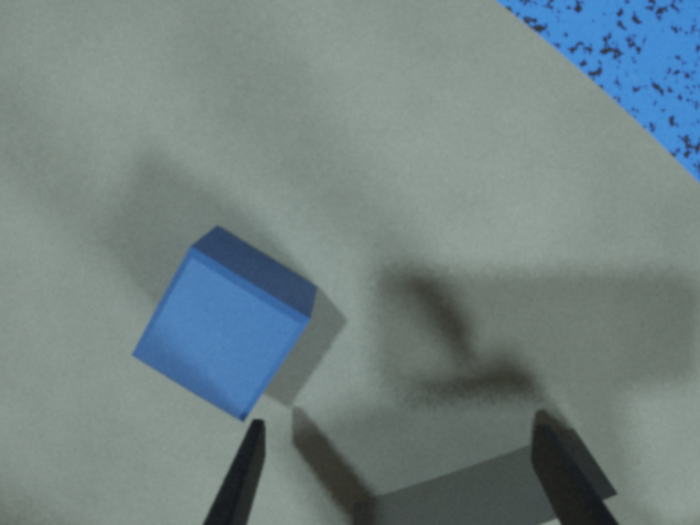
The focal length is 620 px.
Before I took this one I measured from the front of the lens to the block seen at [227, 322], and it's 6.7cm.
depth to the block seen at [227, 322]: 6.7cm.
